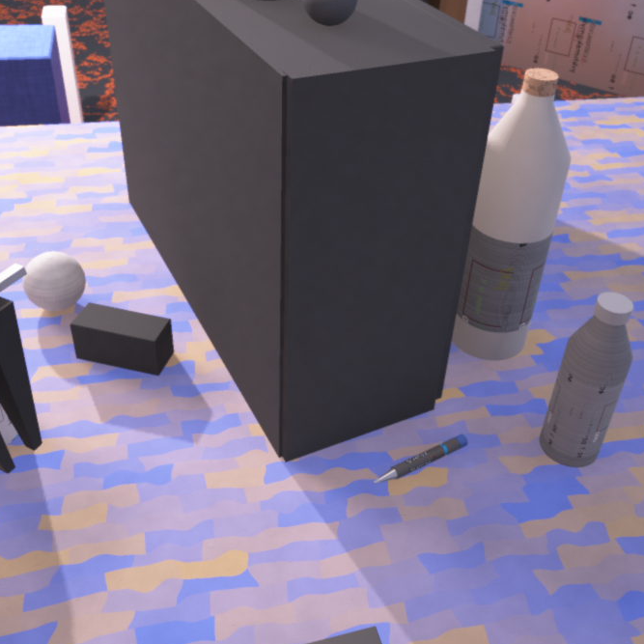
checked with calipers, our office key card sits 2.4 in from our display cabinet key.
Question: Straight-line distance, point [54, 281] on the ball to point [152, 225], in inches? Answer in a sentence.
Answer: It comes to 6.9 in.

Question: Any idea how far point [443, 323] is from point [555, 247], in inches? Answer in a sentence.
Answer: It's about 15.6 in.

